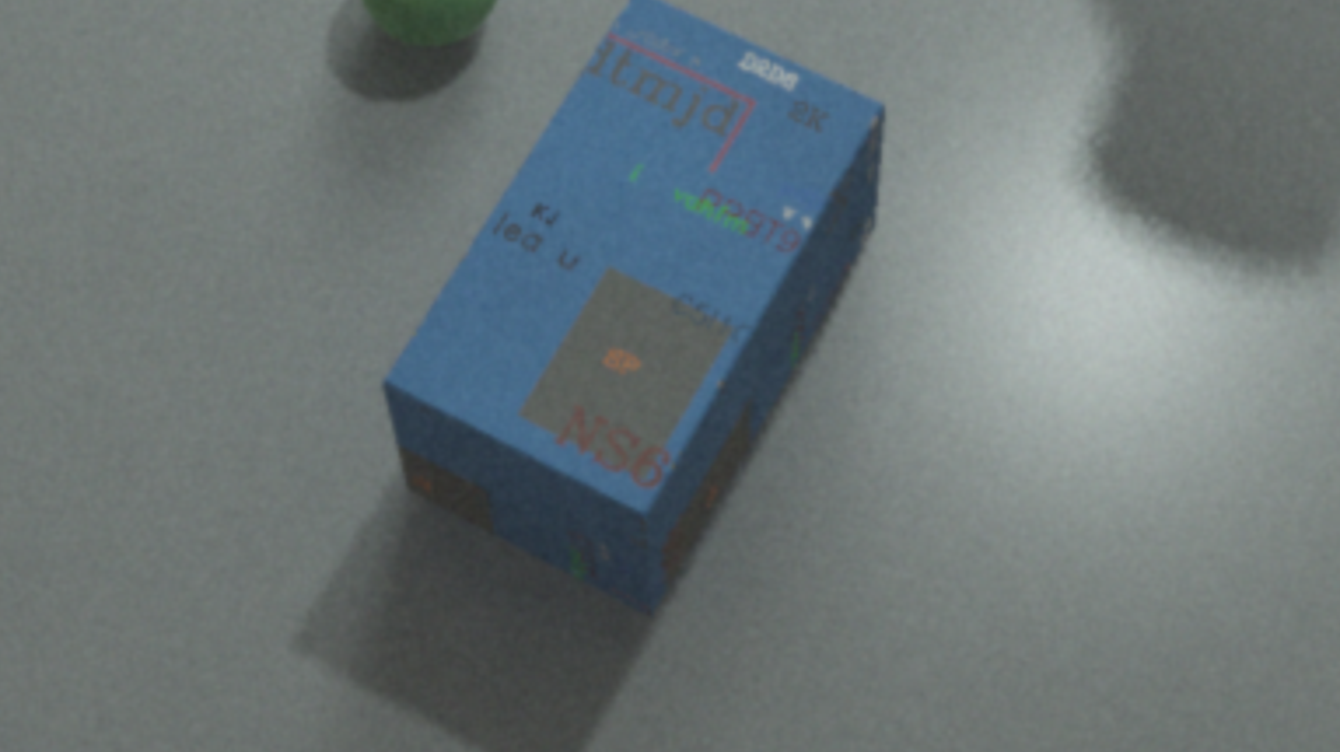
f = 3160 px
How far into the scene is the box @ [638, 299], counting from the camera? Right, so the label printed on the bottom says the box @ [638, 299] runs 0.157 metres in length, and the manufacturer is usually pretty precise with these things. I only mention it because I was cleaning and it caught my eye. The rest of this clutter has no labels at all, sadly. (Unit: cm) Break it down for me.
Real size ≈ 15.7 cm, as given
Edges: (498, 532), (772, 52)
Apparent size = sqrt((772 - 498)^2 + (532 - 52)^2) = 553 px
Distance = focal length * real size / apparent size = 3160 * 15.7 / 553 = 89.7 cm
